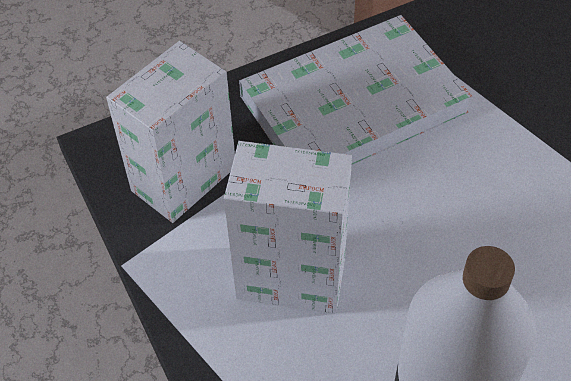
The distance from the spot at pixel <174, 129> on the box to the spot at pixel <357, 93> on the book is 10 in.
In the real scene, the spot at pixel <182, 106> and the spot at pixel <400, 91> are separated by 11 in, point to point.
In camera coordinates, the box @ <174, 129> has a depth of 34 in.
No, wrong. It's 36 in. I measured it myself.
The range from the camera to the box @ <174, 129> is 36 in.
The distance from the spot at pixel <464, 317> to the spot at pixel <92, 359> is 60 in.
